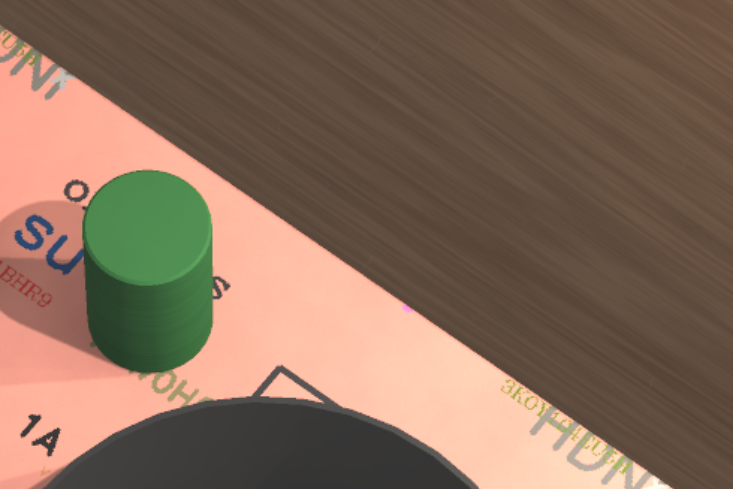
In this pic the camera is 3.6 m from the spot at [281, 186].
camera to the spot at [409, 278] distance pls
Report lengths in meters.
3.58 m.

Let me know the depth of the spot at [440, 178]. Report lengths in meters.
3.43 m.

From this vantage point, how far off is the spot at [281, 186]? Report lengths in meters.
3.6 m.

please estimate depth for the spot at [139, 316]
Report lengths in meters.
2.69 m.

